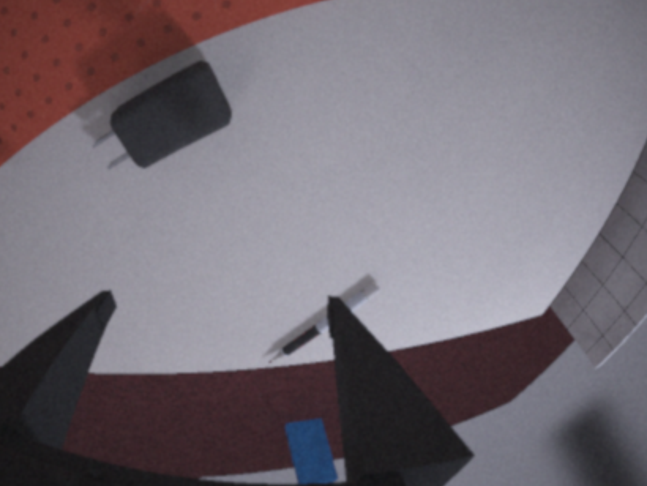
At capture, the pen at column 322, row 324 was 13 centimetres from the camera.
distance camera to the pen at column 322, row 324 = 13 centimetres
